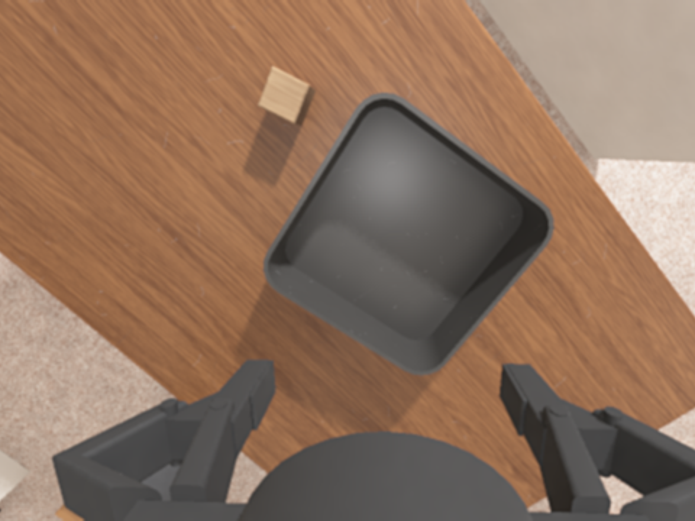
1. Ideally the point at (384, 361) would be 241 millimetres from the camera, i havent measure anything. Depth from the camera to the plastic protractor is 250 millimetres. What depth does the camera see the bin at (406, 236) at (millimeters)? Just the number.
366
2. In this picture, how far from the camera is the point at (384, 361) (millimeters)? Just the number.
412
